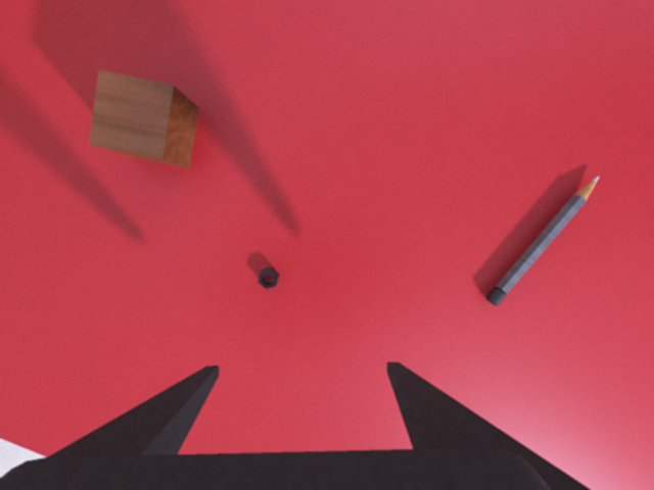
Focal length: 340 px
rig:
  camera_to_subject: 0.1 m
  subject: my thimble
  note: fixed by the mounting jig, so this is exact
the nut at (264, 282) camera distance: 0.18 m
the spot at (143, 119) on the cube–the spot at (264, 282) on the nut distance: 0.09 m
